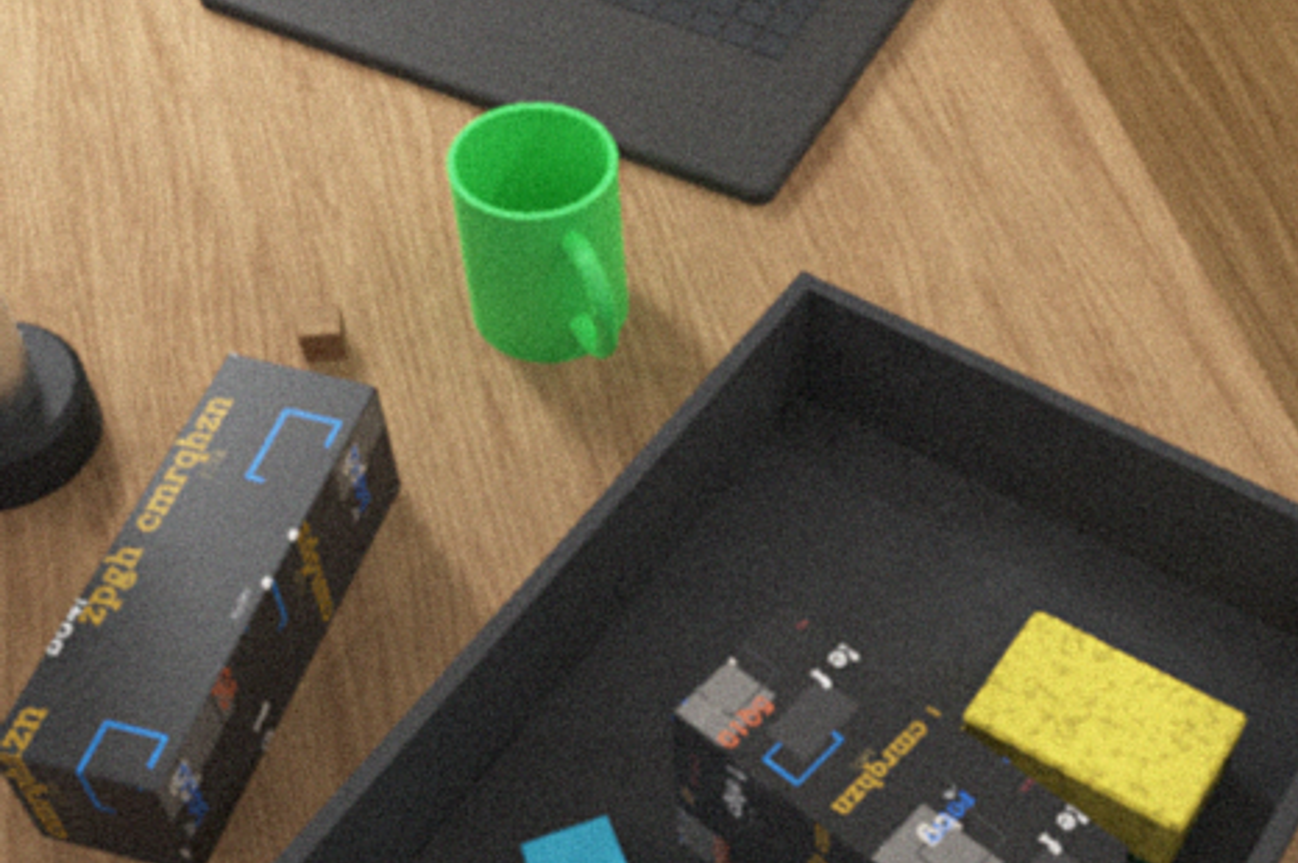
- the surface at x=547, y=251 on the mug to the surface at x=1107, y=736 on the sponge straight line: 33 centimeters.
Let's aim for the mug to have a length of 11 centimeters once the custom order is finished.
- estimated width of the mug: 7 centimeters.
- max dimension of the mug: 12 centimeters.
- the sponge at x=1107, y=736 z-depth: 76 centimeters.
